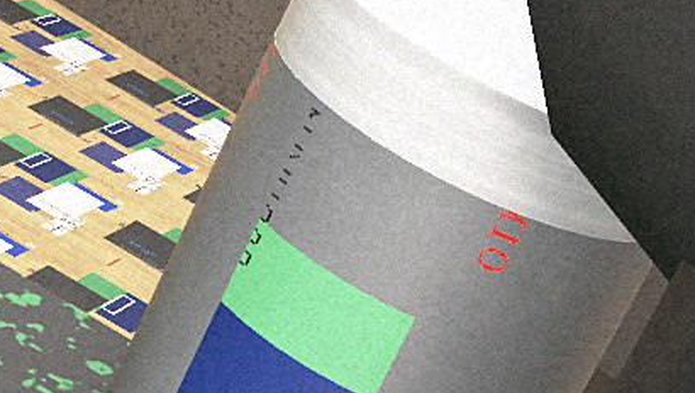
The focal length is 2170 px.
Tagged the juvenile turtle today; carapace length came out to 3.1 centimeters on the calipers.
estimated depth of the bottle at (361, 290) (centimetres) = 29
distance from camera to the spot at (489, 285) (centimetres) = 29
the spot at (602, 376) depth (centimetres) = 173
